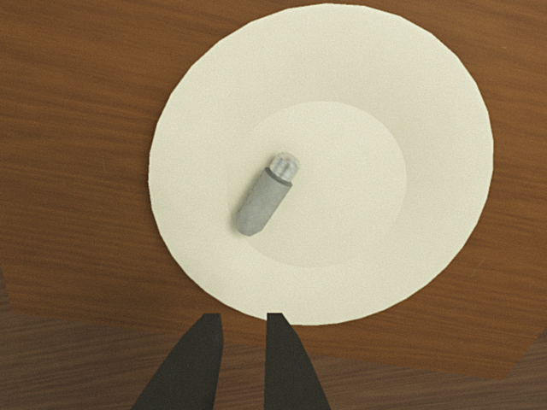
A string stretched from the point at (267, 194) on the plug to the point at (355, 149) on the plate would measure 6 cm.
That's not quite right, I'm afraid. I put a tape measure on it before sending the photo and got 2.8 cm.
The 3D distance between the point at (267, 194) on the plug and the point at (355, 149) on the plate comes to 2.8 cm.
